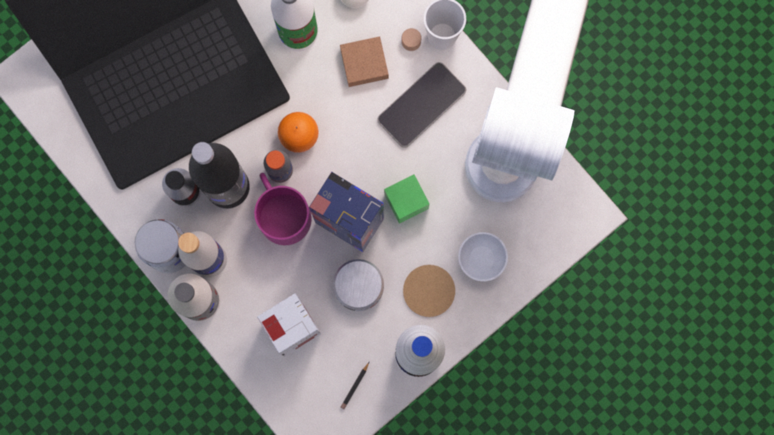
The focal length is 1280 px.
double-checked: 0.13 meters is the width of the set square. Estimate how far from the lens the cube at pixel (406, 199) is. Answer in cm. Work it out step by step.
Actual size ≈ 5.8 cm
Edge pixels: (391, 206), (422, 190)
Size in the image = √((422 − 391)² + (206 − 190)²) = 35 px
Distance = focal length × actual size ÷ size in the image = 1280 × 5.8 ÷ 35 = 212.1 cm
